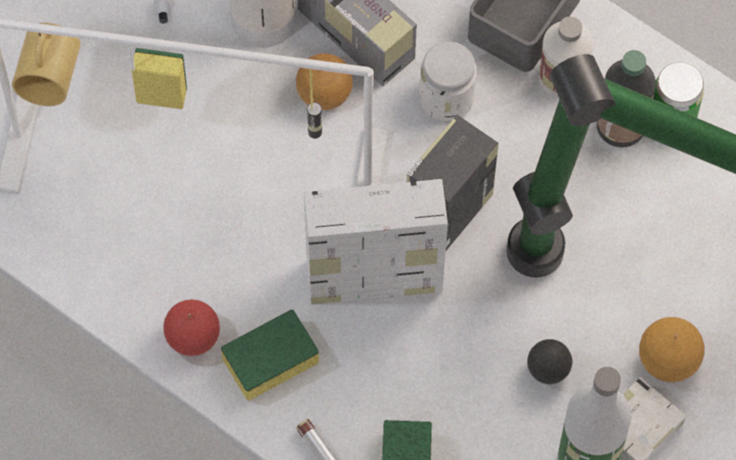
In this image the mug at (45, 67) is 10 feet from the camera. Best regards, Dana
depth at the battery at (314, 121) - 10.2 feet
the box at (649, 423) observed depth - 10.2 feet
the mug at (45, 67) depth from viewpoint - 10 feet
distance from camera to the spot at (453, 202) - 10.2 feet
